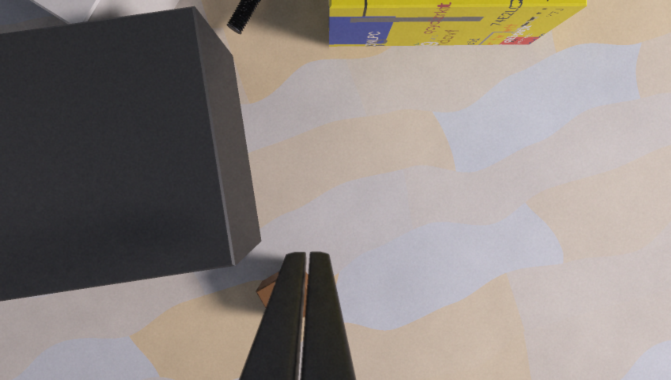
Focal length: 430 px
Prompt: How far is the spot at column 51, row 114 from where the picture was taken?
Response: I'd estimate 0.149 m.

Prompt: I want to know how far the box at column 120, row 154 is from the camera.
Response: It's about 0.15 m away.

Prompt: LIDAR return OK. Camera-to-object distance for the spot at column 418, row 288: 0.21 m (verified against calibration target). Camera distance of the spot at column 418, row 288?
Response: According to the information above, 0.21 m.

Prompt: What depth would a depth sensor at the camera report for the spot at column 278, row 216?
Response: The camera is 0.208 m from the spot at column 278, row 216.

